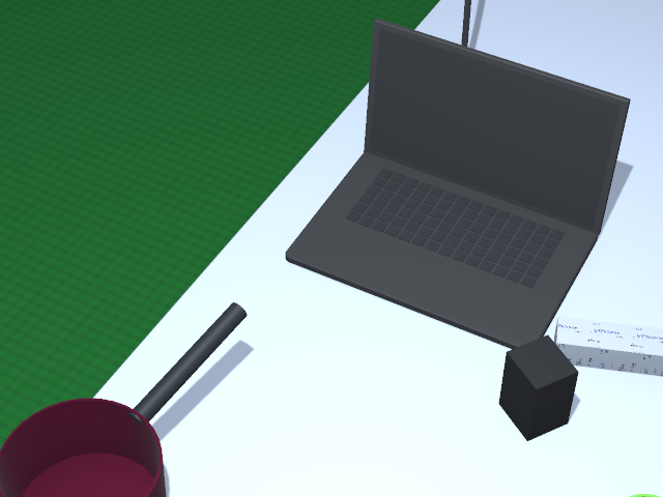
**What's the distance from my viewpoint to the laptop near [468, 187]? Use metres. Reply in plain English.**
Measured from the camera, the laptop near [468, 187] is 1.83 meters away.

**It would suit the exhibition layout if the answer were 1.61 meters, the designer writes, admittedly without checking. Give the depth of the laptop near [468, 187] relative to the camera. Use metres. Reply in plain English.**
In camera coordinates, the laptop near [468, 187] has a depth of 1.83 meters.

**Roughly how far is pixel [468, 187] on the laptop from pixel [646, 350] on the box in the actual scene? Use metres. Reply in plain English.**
The direct distance between pixel [468, 187] on the laptop and pixel [646, 350] on the box works out to 0.36 meters.

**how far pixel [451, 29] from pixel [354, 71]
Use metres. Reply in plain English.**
In the real scene, pixel [451, 29] and pixel [354, 71] are separated by 1.24 meters, point to point.

